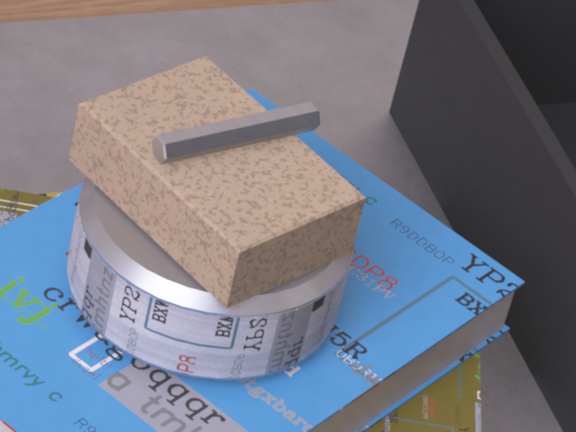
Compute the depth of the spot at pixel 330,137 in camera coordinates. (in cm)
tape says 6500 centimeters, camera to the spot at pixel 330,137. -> That 6500 centimeters doesn't fit this picture. I'd estimate 107.8 centimeters.
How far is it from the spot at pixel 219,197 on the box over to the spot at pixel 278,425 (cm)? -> ~7.2 centimeters
